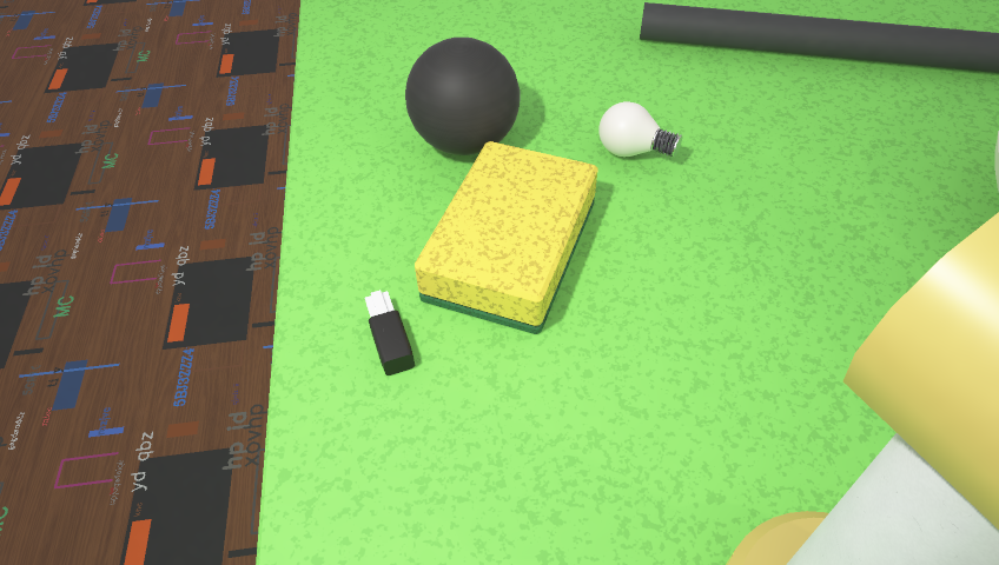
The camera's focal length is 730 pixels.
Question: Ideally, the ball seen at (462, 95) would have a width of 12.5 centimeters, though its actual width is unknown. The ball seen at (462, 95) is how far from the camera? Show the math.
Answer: True span ~ 6.3 cm
Endpoints: (405, 95), (518, 95)
Span in the image = 518 - 405 = 113 px
Depth = focal length * true span / span in the image = 730 * 6.3 / 113 = 40.7 cm
